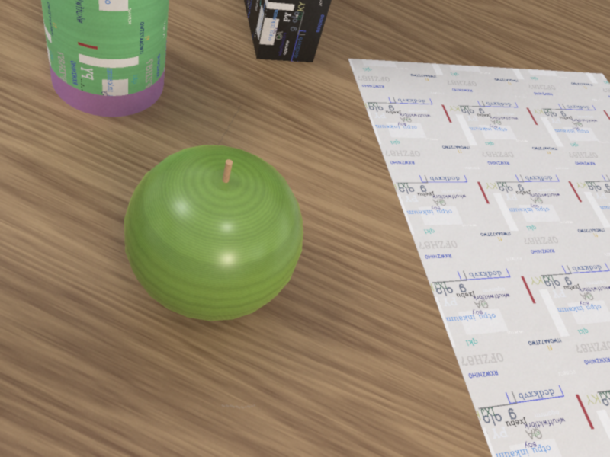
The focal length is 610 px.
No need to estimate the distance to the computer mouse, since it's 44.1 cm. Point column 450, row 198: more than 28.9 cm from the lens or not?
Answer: Yes
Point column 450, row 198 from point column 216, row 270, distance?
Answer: 17.4 cm
